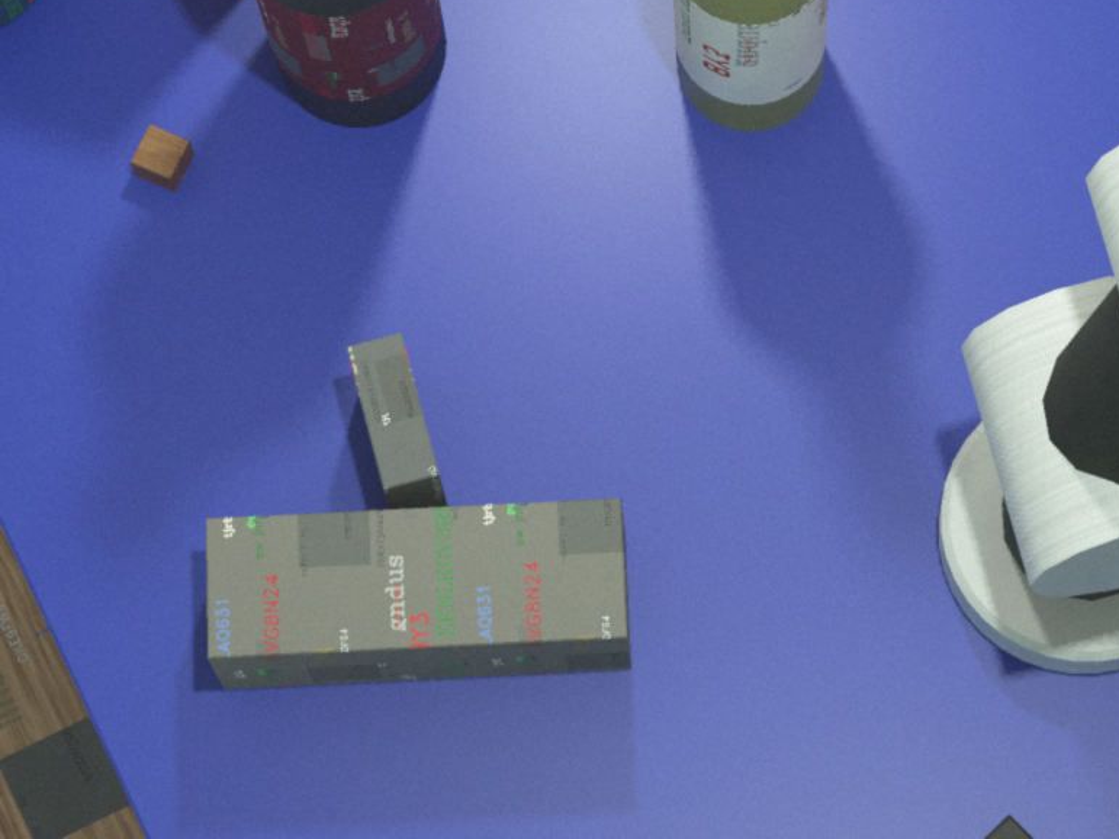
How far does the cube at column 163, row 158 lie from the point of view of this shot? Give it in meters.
2.16
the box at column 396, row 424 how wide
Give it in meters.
0.03
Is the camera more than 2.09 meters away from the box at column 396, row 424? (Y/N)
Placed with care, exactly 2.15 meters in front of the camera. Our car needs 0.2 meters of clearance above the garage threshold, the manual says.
Y.
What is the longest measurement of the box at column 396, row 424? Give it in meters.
0.09
